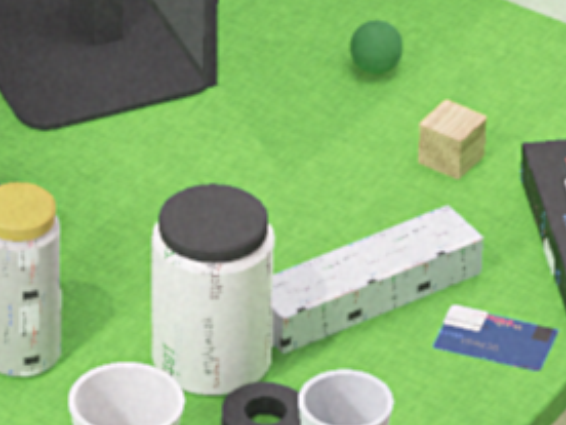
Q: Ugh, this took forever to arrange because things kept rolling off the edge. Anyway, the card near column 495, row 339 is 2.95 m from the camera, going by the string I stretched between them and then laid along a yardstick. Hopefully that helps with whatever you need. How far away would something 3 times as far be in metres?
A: 8.85
